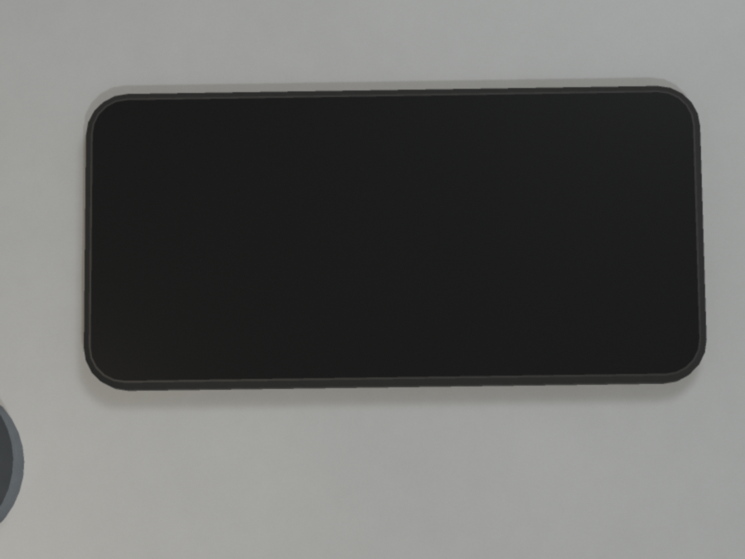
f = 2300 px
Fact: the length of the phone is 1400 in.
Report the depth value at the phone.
roughly 23 in

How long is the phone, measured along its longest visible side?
I think there's been a mix-up: it looks like 6 in, not 1400 in.

